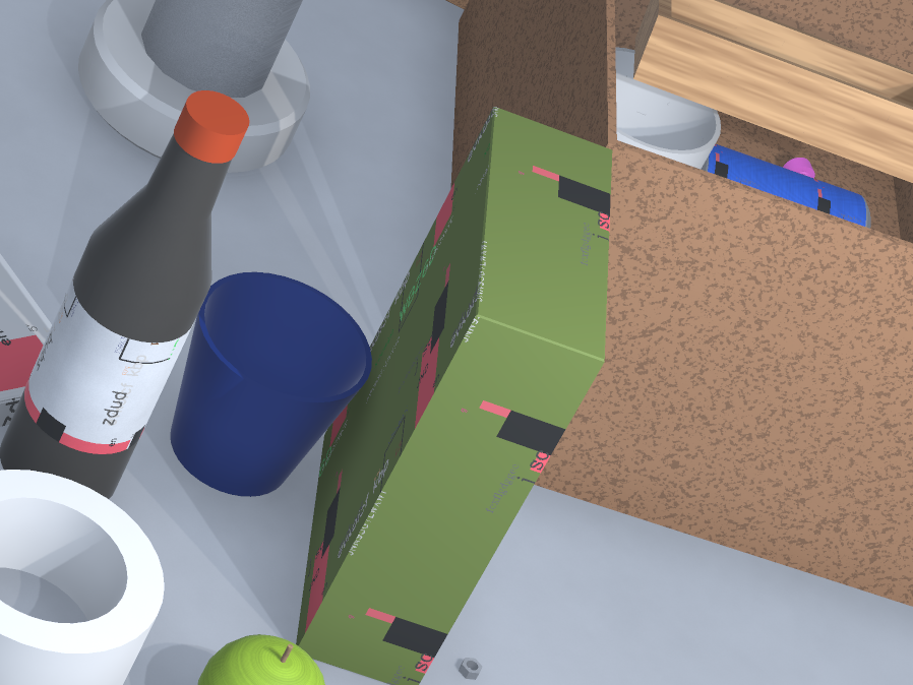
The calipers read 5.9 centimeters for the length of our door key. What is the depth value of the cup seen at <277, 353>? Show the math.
Actual size ≈ 7.8 cm
Endpoints: (188, 353), (333, 420)
Size in the image = sqrt((333 - 188)^2 + (420 - 353)^2) = 160 px
Focal length ≈ 3380 px
Depth = focal length * actual size / size in the image = 3380 * 7.8 / 160 = 164.8 cm
